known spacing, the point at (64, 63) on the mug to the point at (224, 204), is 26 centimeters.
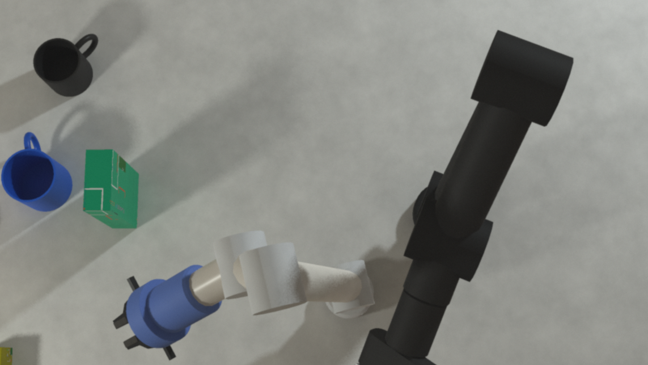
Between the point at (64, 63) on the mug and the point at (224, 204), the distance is 26 centimeters.
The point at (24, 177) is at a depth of 109 centimeters.
